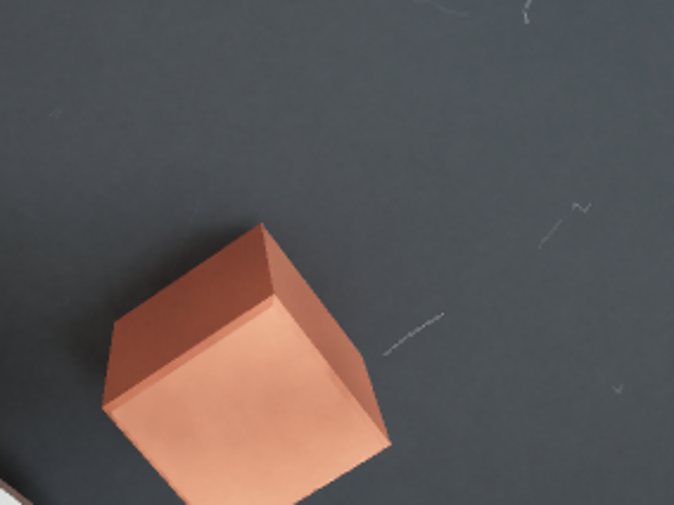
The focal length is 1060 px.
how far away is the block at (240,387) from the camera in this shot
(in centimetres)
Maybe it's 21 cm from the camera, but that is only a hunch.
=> About 16 cm from the camera.
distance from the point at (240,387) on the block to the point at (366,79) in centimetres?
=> Looks like 6 cm.
